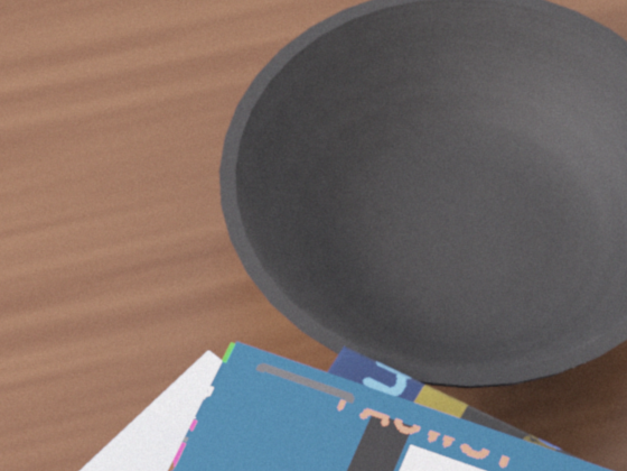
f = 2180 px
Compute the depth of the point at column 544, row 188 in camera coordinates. ~42.5cm
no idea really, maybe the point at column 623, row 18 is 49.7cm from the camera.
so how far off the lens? ~45.4cm
